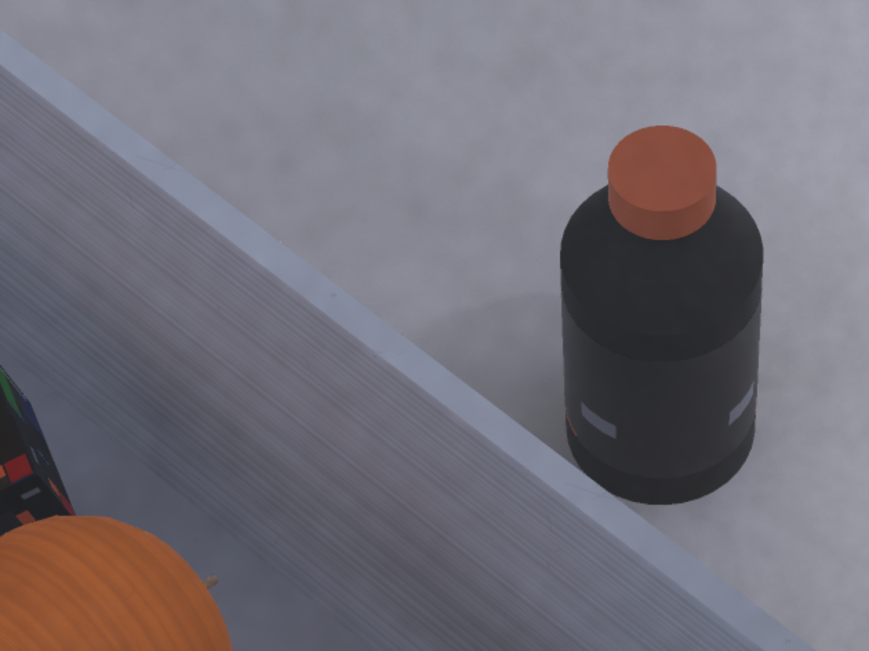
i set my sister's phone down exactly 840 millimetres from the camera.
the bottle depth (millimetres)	941
